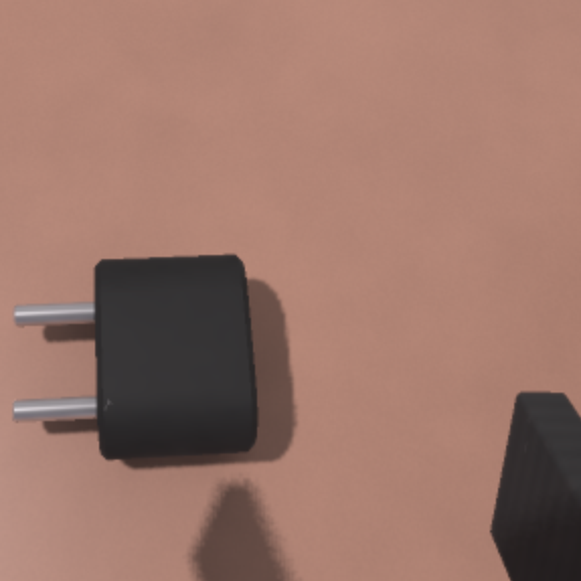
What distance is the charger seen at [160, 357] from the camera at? Approx. 16.5 cm
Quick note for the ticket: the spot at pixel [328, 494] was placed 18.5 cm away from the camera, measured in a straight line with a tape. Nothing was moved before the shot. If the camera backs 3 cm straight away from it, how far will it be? 21.5 cm
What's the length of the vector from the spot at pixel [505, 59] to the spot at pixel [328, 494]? Approx. 11.5 cm
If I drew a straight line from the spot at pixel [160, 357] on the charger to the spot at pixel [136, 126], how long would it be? Approx. 6.6 cm
